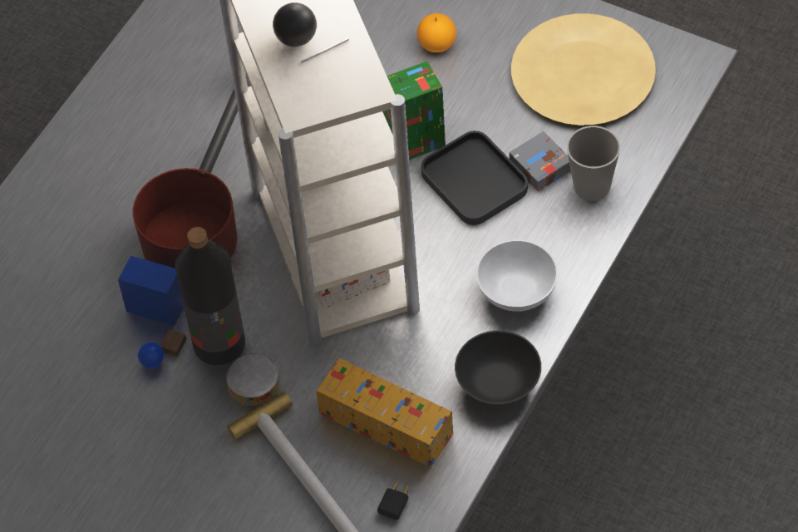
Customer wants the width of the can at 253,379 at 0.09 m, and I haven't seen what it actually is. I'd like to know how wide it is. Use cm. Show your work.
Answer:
Distance ~ 378.2 cm
Endpoints: (227, 379), (278, 379)
Size in pixels = 278 - 227 = 51 px
Focal length ~ 2320 px
True size = distance * size in pixels / focal length = 378.2 * 51 / 2320 = 8.3 cm
